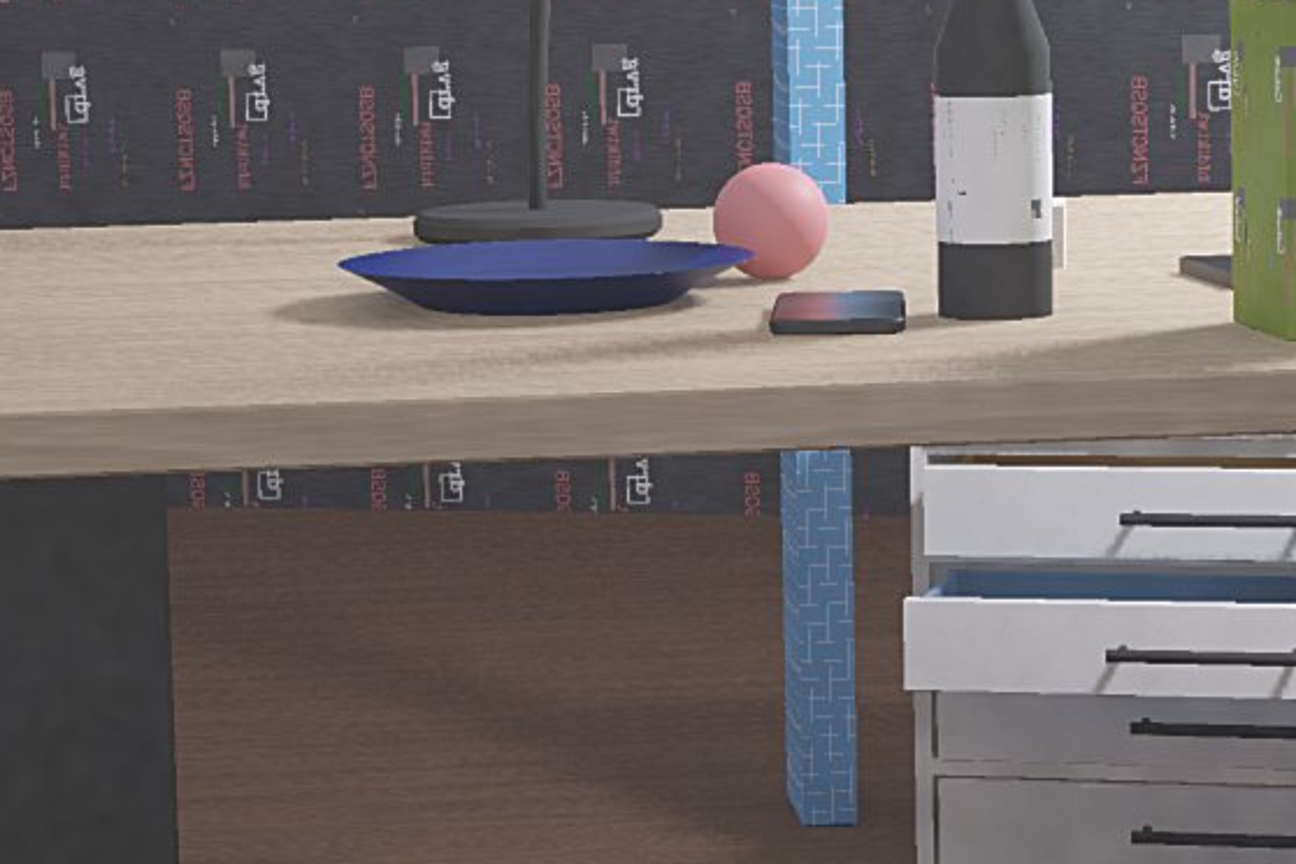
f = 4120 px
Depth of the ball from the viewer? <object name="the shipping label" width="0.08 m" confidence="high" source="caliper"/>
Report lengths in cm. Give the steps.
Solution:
Actual span ~ 6.5 cm
Opposite edges: (729, 180), (810, 261)
Span in the image = sqrt((810 - 729)**2 + (261 - 180)**2) = 115 px
Depth = focal length * actual span / span in the image = 4120 * 6.5 / 115 = 232.9 cm
